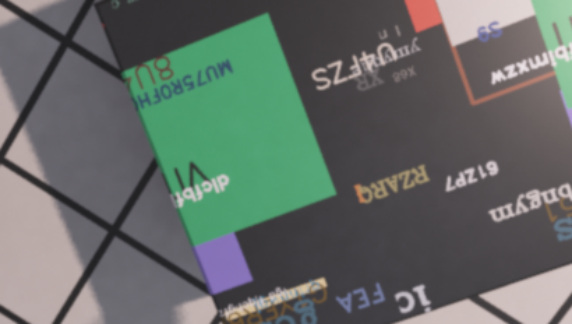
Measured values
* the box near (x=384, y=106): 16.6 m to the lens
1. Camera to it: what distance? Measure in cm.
I think there's been a mix-up: it looks like 16.6 cm, not 16.6 m.
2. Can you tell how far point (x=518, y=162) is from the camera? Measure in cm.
~16.8 cm
